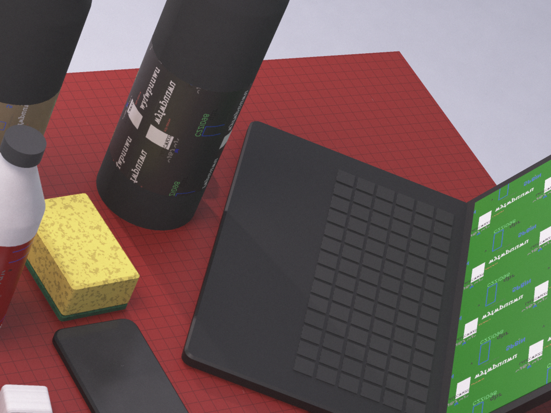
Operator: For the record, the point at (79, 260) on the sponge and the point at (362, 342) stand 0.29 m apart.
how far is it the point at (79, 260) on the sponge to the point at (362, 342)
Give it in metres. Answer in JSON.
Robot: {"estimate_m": 0.29}
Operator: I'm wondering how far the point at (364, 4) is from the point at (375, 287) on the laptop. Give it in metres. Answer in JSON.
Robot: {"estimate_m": 1.82}
